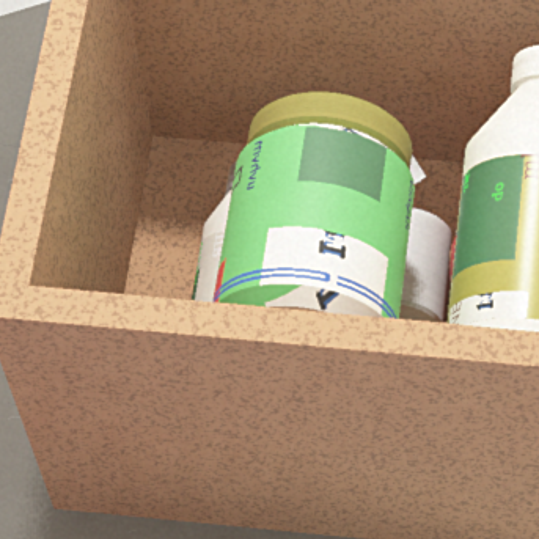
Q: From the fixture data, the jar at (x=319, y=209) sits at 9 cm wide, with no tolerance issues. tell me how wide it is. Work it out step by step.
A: Real size = 9.0 cm (your figure)
So the width is 9.0 cm.
